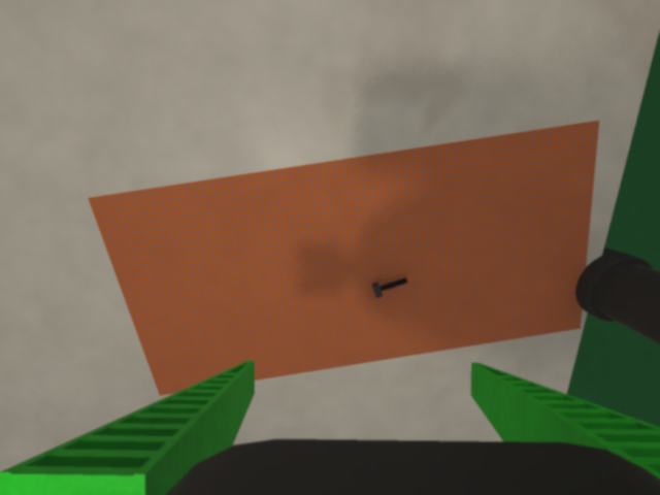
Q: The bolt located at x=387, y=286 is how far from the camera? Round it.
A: about 39 centimeters
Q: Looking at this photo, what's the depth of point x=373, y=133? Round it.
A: about 35 centimeters
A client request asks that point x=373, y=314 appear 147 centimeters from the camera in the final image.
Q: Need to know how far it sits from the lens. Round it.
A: about 41 centimeters
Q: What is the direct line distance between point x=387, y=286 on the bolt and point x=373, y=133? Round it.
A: about 18 centimeters
